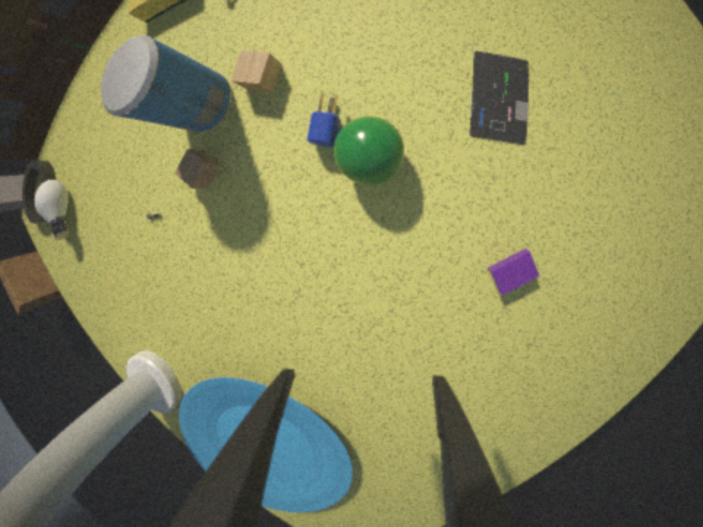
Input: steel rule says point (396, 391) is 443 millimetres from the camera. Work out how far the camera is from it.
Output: 443 millimetres
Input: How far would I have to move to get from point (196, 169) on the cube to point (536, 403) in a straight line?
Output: About 577 millimetres
